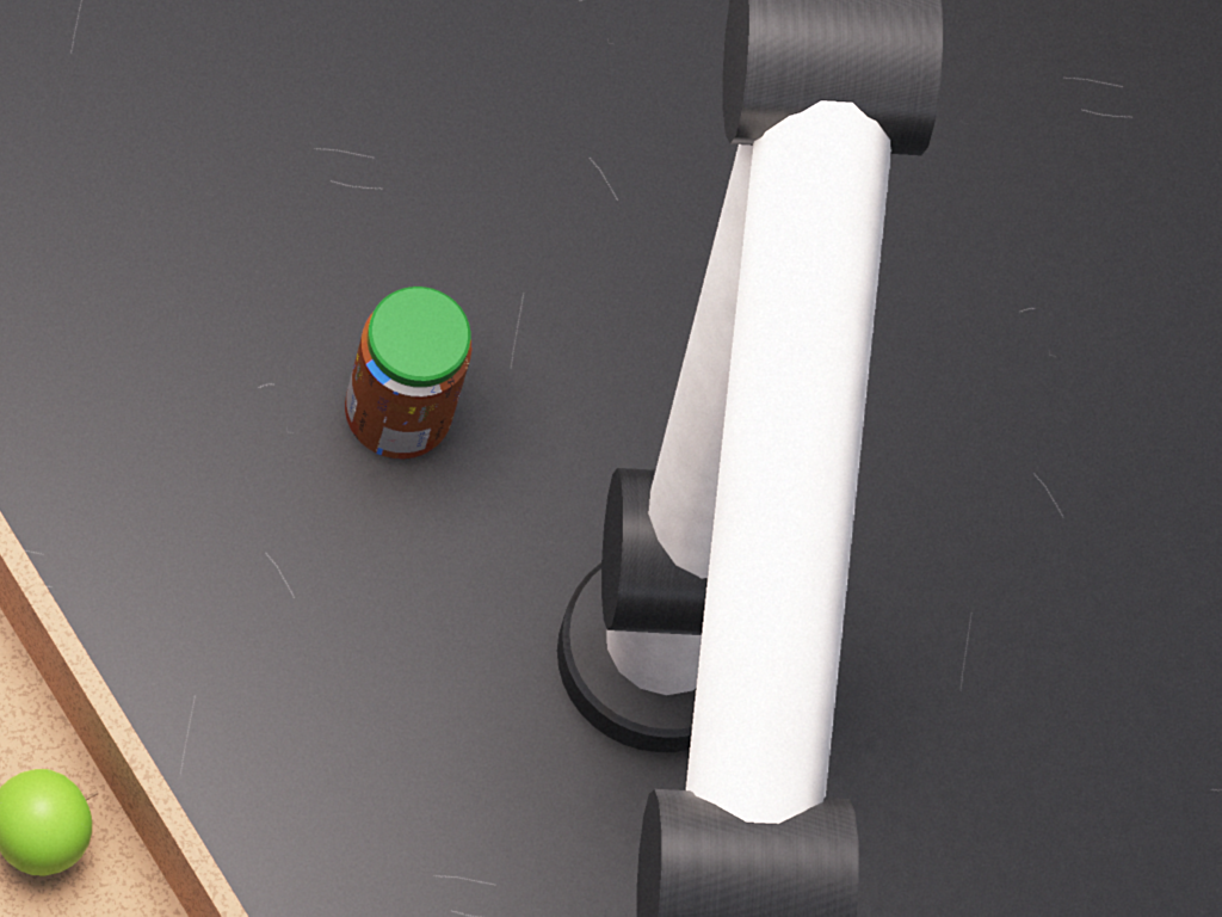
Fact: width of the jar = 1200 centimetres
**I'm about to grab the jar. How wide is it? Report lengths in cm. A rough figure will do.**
1200 centimetres can't be right. It looks like about 7 centimetres.

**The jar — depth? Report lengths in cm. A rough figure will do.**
Close to 452 centimetres.

